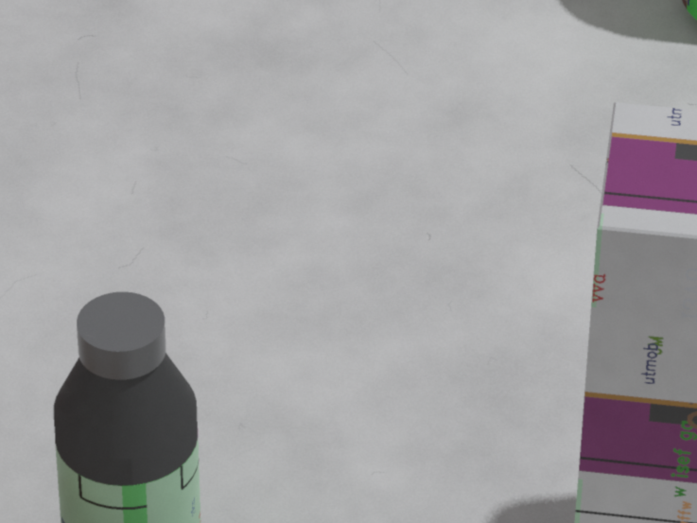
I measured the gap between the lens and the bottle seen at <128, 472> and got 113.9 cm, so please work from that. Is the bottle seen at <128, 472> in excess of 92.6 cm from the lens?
yes

